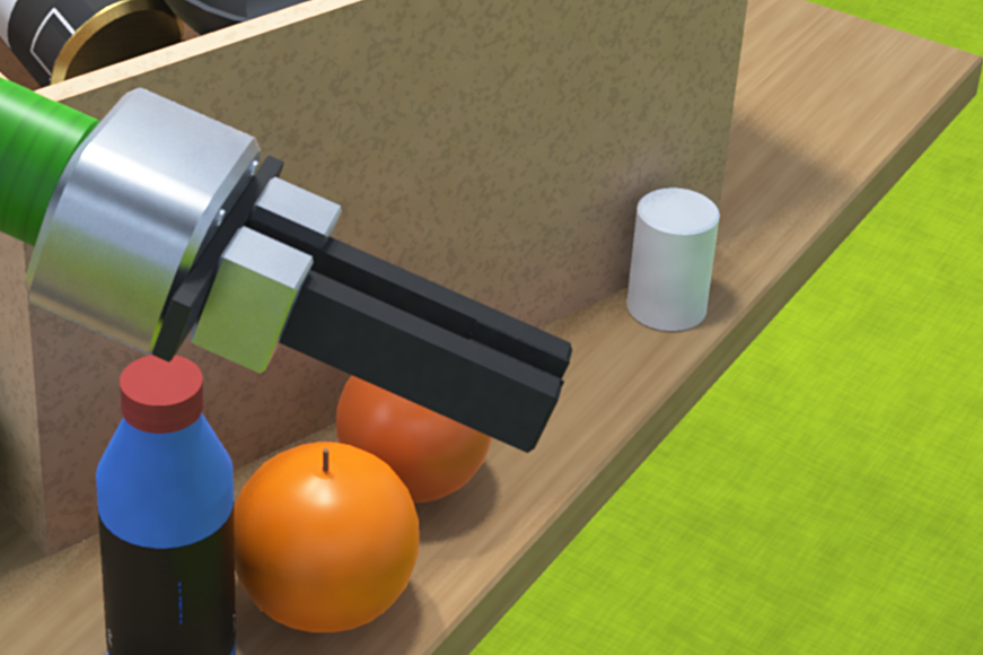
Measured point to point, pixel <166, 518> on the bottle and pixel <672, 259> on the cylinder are 34 cm apart.
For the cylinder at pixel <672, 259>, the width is 4 cm.
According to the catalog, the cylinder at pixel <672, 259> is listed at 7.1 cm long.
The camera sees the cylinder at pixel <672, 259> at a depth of 100.7 cm.
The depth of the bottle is 75.7 cm.
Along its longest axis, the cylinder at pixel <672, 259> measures 7.1 cm.
